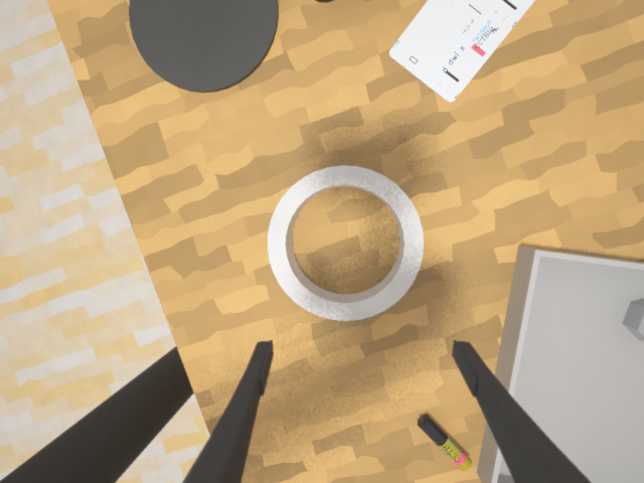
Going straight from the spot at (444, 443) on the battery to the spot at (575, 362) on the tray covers 10.4 cm.
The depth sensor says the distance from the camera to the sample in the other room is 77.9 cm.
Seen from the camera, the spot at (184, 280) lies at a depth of 27.3 cm.
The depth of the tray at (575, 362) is 24.9 cm.
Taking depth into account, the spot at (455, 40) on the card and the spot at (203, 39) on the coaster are 16.8 cm apart.
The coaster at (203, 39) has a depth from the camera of 25.2 cm.
